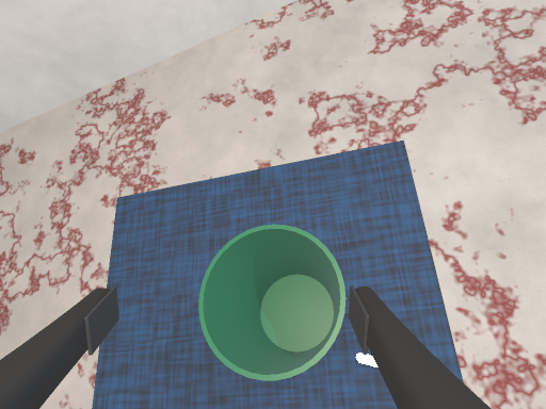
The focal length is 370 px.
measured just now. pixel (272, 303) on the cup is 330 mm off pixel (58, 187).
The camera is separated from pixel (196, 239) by 392 mm.
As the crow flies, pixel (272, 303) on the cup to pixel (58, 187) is 330 mm.
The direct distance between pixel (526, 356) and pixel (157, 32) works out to 732 mm.
